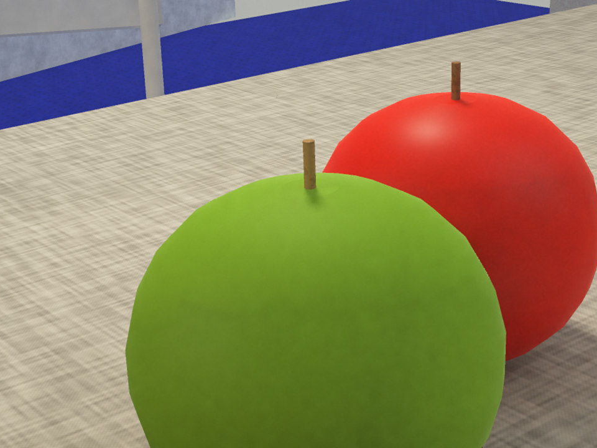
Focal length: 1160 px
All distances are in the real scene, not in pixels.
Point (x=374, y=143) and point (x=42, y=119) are 149 inches apart.
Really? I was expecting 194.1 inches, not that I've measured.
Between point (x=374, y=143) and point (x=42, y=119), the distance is 149 inches.
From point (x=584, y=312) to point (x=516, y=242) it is 3.3 inches.
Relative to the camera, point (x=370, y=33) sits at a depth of 203.7 inches.
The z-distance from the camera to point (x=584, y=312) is 14.4 inches.
